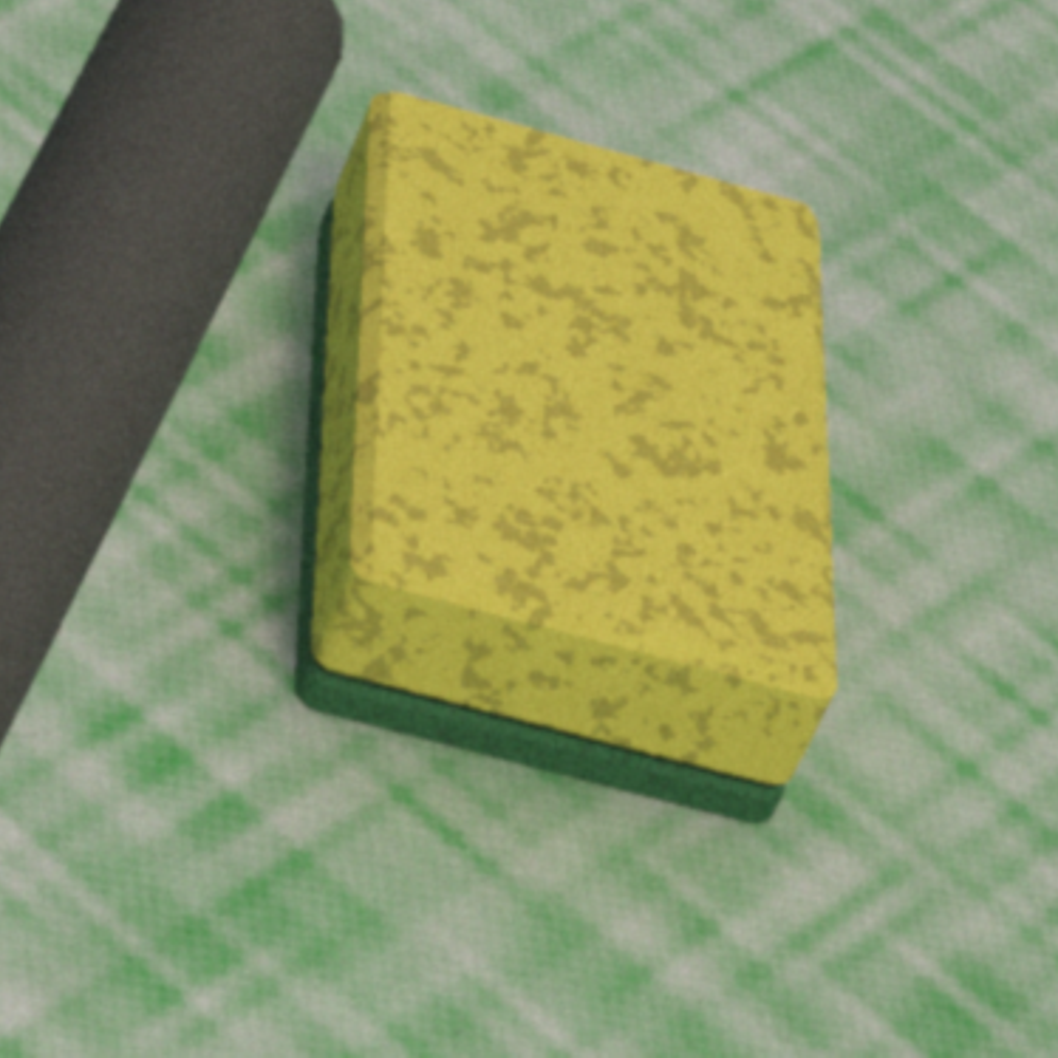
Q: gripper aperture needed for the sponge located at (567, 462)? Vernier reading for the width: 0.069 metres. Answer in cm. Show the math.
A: Physical span = 6.9 cm, as given
No estimate is needed, so the answer is 6.9 cm.
